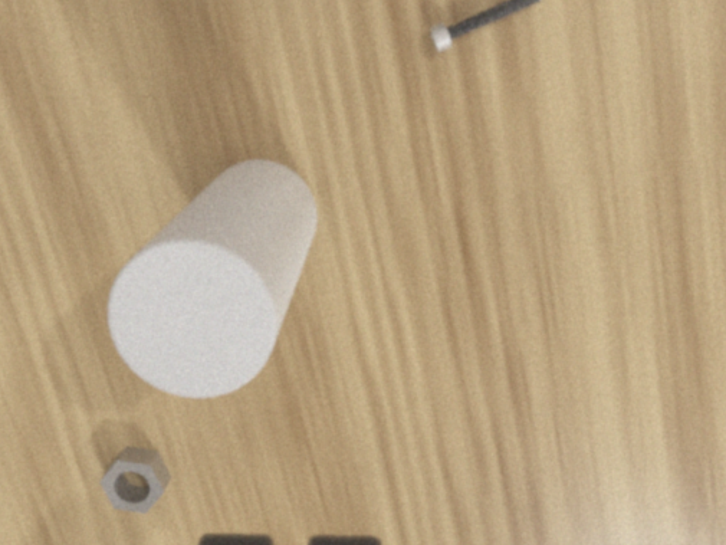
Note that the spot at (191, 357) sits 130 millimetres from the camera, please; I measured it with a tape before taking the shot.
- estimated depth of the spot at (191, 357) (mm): 130
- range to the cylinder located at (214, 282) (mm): 126
